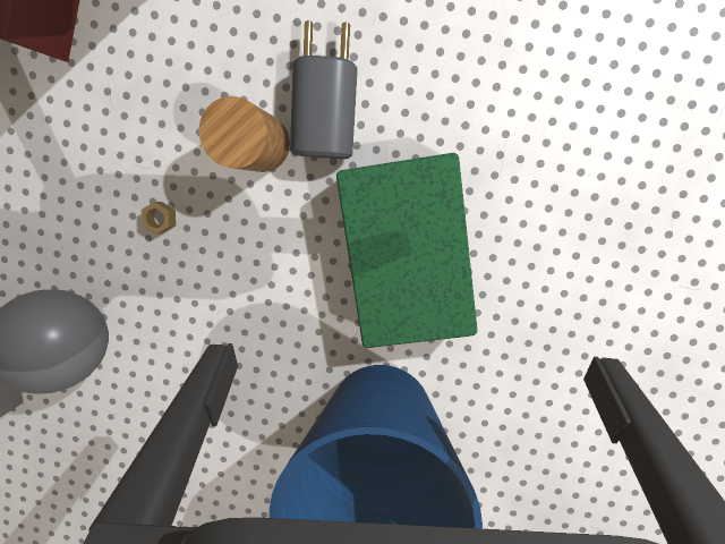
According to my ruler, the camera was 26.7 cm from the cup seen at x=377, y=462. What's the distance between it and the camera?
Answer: 26.7 cm
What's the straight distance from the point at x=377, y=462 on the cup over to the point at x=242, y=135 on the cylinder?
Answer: approximately 20.2 cm
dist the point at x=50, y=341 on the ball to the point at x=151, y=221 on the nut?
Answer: approximately 8.1 cm
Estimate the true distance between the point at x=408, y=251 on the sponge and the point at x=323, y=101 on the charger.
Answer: approximately 8.5 cm
